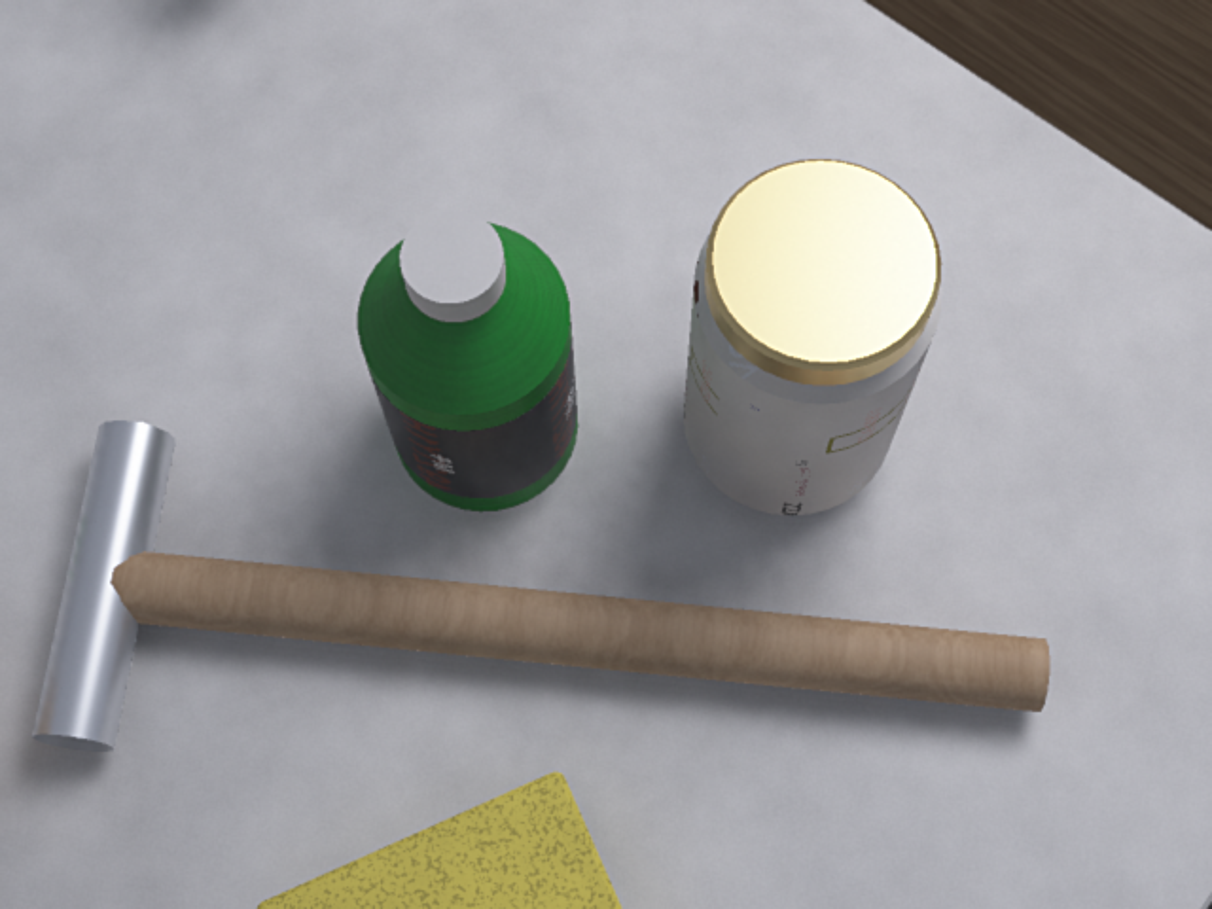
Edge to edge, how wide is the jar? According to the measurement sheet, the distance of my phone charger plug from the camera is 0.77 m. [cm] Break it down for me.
Depth ≈ 53.8 cm
Edge pixels: (690, 327), (927, 347)
Size in the image = sqrt((927 - 690)^2 + (347 - 327)^2) = 238 px
Focal length ≈ 1790 px
Real size = depth * size in the image / focal length = 53.8 * 238 / 1790 = 7.2 cm
